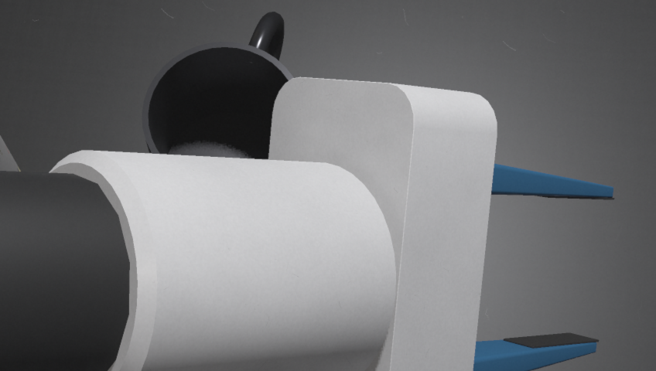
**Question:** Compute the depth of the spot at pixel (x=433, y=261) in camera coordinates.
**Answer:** ~0.319 metres

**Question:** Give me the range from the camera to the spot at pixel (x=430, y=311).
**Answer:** ~0.32 metres

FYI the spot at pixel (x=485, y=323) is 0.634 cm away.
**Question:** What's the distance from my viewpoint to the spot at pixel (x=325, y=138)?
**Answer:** ~0.334 metres

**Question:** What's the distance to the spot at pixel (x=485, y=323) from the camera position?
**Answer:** About 0.634 metres, going by the photo. Is 0.634 cm a typo?

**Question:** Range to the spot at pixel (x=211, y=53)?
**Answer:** ~0.599 metres

